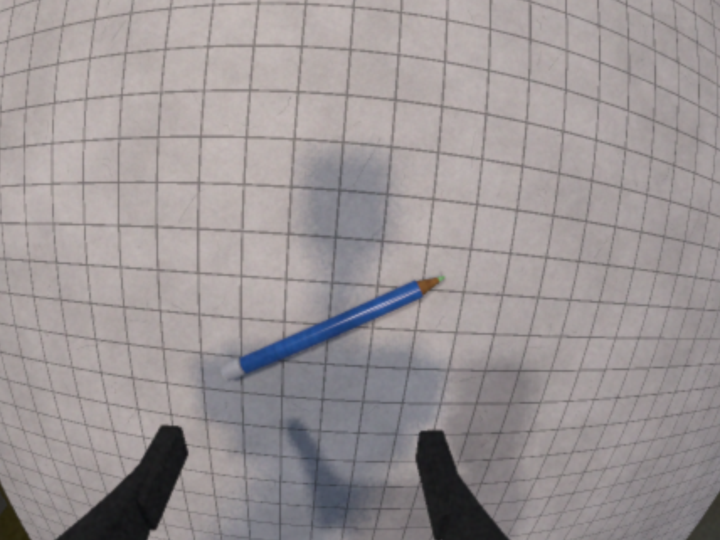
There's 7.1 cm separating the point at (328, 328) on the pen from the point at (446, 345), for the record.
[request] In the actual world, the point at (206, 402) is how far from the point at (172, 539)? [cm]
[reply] 16.4 cm
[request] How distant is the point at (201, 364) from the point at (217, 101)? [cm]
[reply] 14.9 cm
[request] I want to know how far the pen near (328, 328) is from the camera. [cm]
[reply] 21.1 cm
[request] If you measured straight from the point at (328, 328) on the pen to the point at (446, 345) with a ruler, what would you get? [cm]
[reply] 7.1 cm
